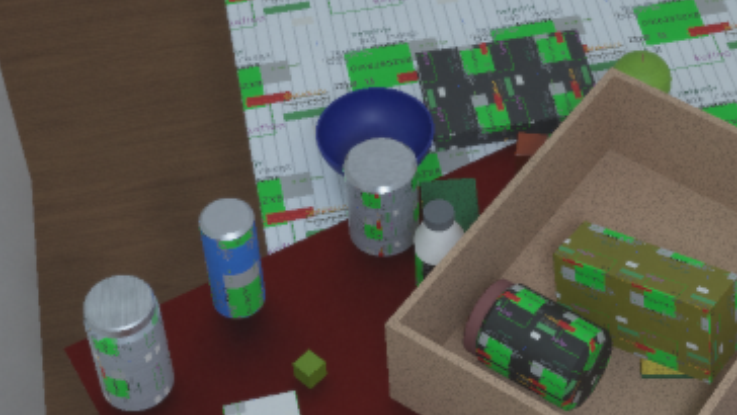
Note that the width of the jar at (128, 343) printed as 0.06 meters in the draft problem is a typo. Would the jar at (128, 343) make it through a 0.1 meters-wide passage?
yes

